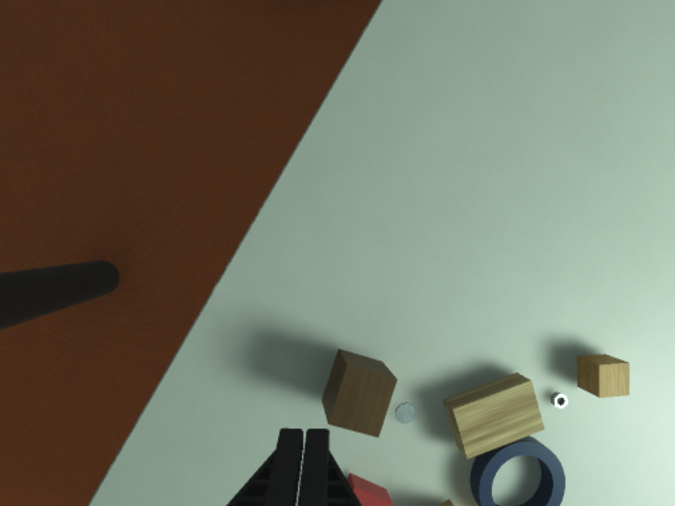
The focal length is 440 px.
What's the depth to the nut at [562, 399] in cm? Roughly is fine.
54 cm
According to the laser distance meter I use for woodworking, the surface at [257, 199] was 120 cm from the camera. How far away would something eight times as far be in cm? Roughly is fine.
960 cm
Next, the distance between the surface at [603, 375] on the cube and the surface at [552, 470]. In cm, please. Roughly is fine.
13 cm
